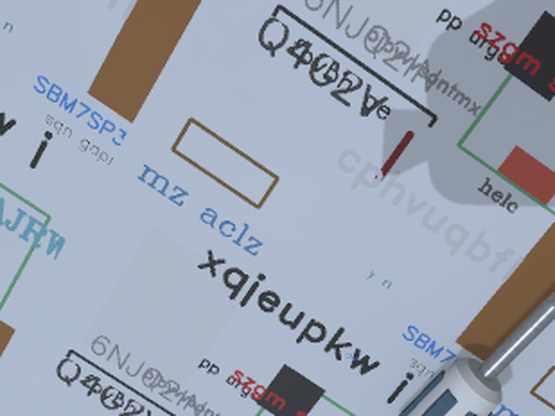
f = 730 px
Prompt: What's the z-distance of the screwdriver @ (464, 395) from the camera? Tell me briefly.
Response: In camera coordinates, the screwdriver @ (464, 395) has a depth of 24.8 cm.

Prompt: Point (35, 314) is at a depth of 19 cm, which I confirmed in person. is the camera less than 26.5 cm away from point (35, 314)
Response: Yep.

